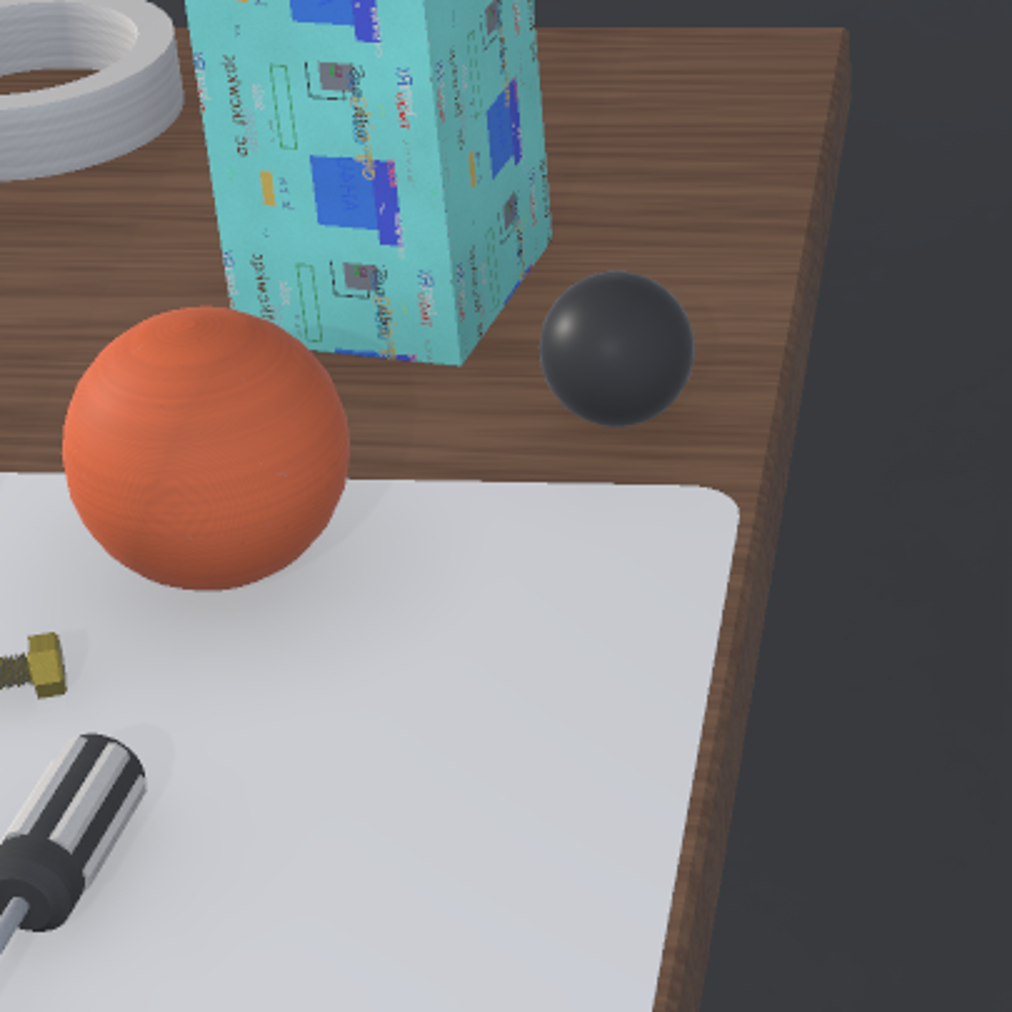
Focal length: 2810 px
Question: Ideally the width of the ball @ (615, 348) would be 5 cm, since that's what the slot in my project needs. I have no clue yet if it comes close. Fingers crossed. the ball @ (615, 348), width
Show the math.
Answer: Distance from the camera ~ 71.0 cm
Endpoints: (540, 349), (693, 349)
Apparent span = 693 - 540 = 153 px
Physical span = distance from the camera * apparent span / focal length = 71.0 * 153 / 2810 = 3.9 cm
